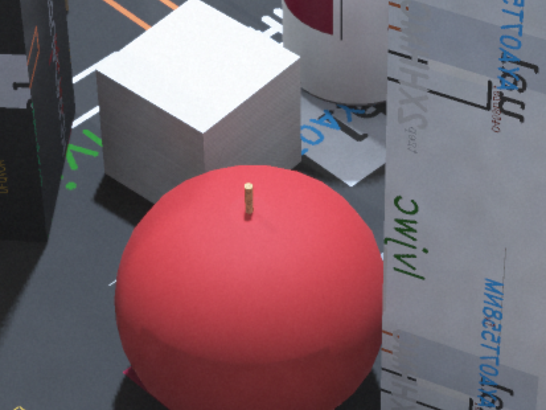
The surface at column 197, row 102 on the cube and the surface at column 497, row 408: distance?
15.1cm
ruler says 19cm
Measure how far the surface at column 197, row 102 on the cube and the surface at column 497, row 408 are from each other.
19cm
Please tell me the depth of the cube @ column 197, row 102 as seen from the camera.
103.1cm
